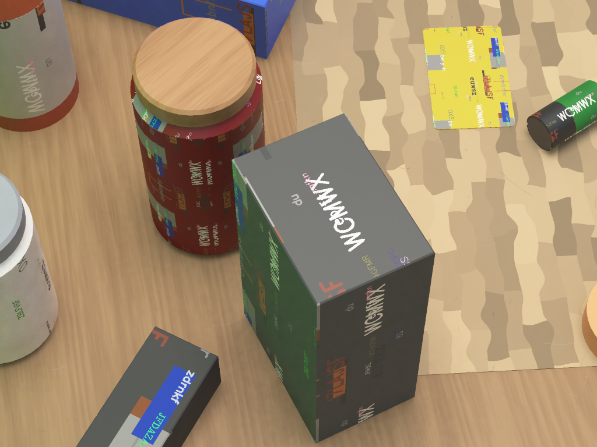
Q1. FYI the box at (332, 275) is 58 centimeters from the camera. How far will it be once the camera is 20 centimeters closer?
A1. 38 centimeters

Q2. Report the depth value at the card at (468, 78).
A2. Around 80.3 centimeters

